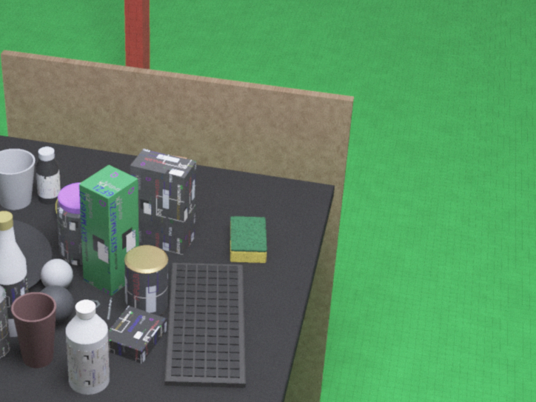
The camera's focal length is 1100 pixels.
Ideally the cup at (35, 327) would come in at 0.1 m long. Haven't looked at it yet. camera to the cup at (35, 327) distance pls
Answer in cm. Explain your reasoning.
Physical size ≈ 12.2 cm
Edge pixels: (33, 292), (33, 367)
Size in the image = 367 - 292 = 75 px
Distance = focal length · physical size / size in the image = 1100 · 12.2 / 75 = 178.9 cm
